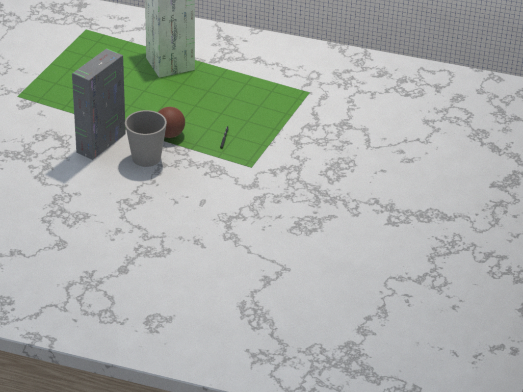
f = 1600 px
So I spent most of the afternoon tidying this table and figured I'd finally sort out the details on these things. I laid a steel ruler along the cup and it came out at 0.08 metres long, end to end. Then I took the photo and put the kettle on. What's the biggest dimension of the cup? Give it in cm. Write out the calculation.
Physical size ≈ 8.0 cm (your figure)
There's nothing to calculate: the length is 8.0 cm.
